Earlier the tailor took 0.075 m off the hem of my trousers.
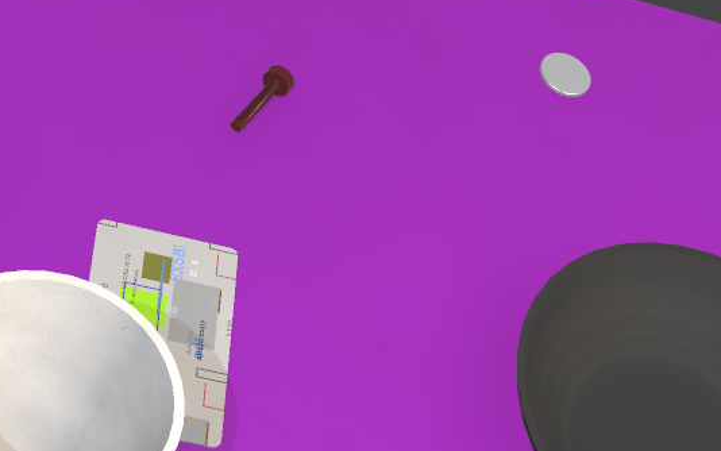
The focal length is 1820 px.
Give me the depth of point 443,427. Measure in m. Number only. 0.667
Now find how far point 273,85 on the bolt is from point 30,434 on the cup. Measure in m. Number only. 0.207
